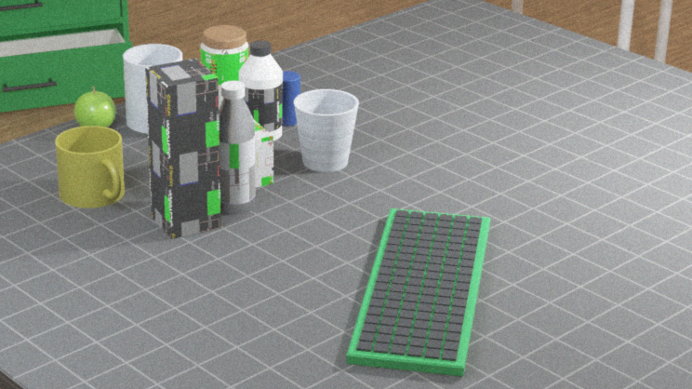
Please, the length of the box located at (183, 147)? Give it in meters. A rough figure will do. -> 0.2 m
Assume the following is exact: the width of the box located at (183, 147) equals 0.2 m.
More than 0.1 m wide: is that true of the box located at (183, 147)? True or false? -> true
